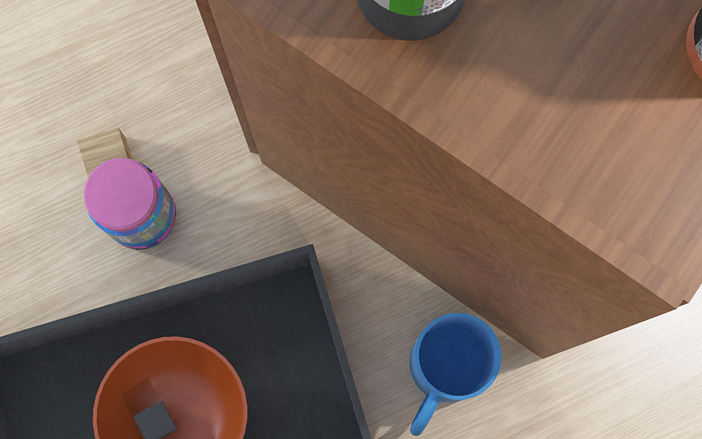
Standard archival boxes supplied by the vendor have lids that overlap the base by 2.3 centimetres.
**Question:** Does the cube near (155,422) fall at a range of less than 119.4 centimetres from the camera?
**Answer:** yep

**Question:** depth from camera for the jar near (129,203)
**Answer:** The depth is 99 centimetres.

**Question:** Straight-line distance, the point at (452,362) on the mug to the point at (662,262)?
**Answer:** I'd say 45 centimetres.

